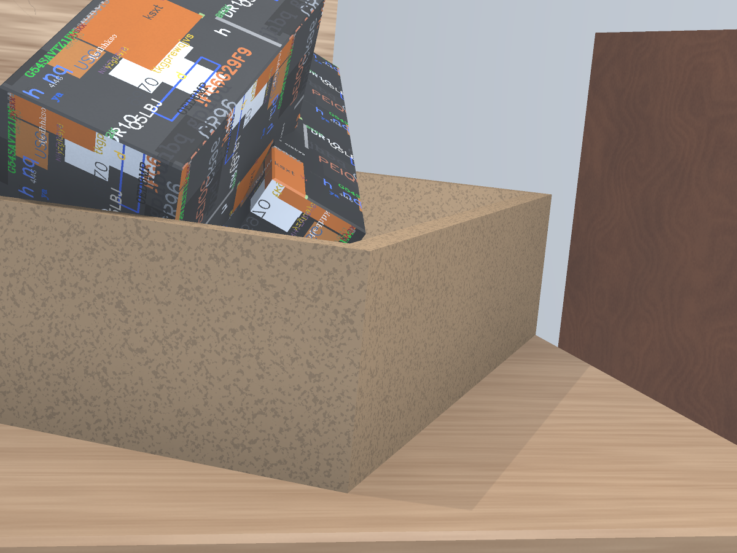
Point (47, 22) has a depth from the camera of 107.8 cm.
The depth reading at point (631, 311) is 101.9 cm.
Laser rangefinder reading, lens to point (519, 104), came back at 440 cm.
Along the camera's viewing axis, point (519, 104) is 440 cm out.
